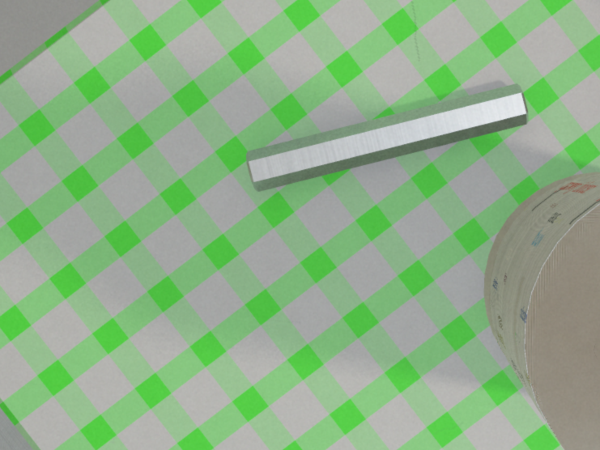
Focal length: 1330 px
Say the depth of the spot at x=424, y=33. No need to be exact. 29 cm from the camera.
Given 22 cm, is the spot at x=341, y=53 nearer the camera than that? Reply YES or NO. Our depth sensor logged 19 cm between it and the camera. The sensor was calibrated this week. YES
